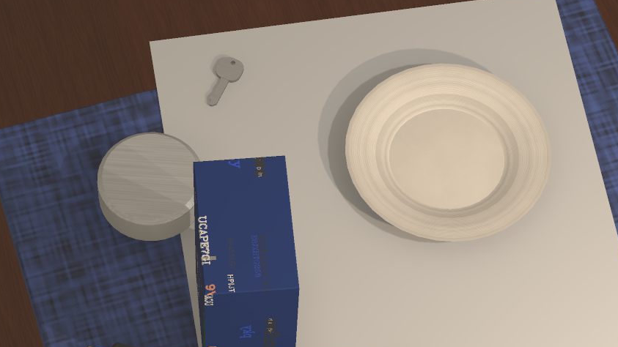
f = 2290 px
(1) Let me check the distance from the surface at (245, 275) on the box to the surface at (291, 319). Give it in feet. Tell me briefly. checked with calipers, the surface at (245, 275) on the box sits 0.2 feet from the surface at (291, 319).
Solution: Straight line: 0.2 feet.
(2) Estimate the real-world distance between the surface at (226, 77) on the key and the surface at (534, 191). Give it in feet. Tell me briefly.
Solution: Straight line: 0.9 feet.
